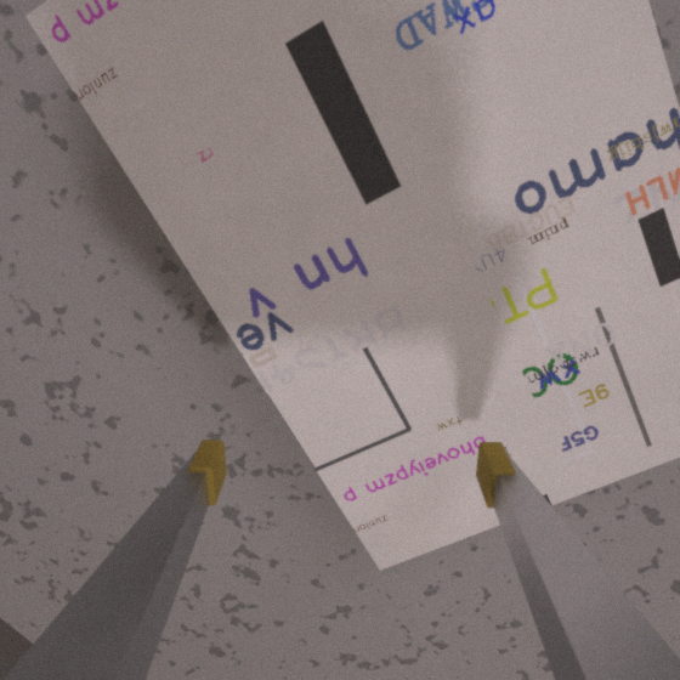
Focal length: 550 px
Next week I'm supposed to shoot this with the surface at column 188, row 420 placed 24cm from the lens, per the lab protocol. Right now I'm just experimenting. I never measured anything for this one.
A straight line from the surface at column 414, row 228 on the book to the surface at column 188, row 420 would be 11.2cm long.
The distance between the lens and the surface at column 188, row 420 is 20.6cm.
